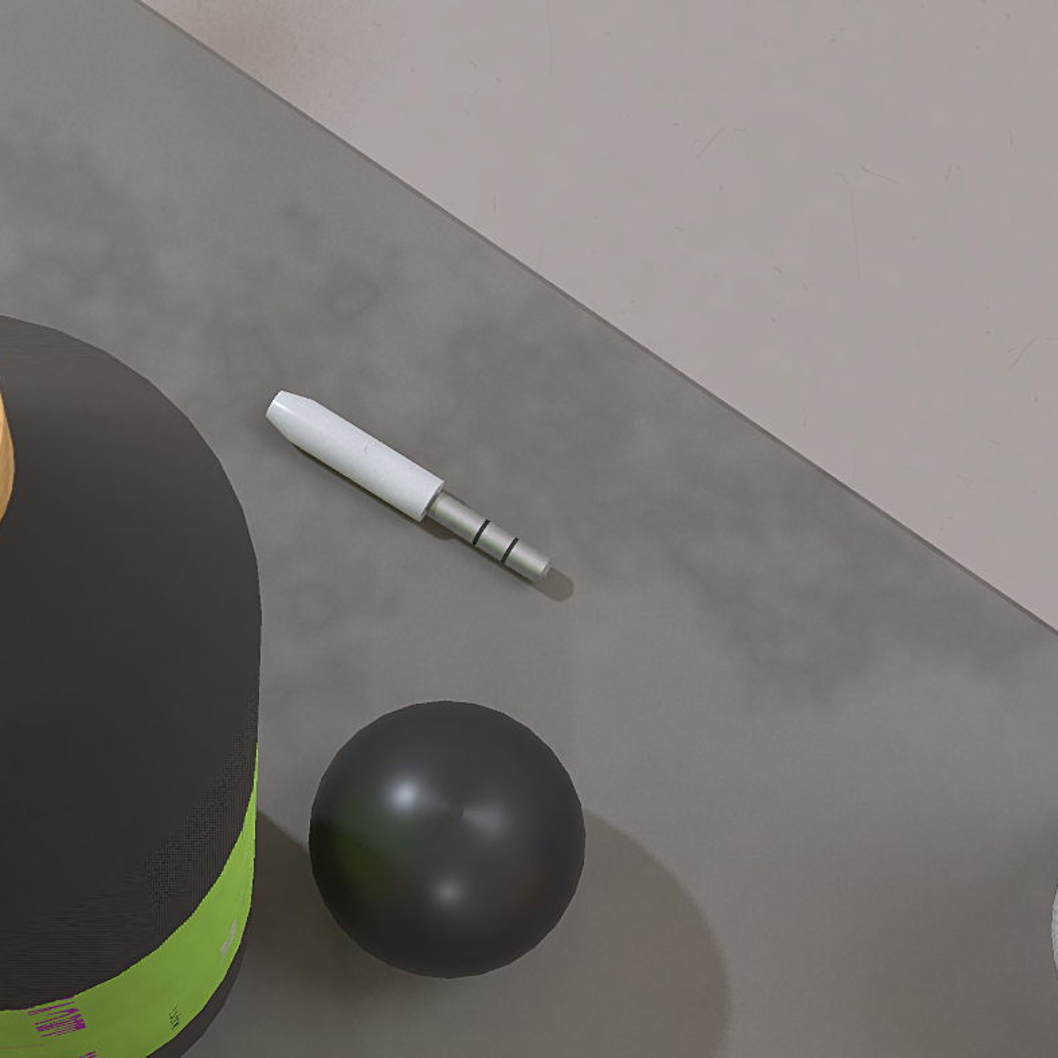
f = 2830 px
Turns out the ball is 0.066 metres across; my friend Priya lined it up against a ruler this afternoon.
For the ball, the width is 0.066 metres.
